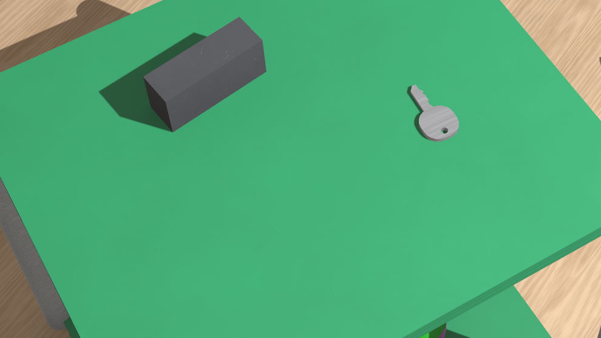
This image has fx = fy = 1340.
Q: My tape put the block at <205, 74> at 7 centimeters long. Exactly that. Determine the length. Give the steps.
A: Real size = 7.0 cm, as given
There's nothing to calculate: the length is 7.0 cm.
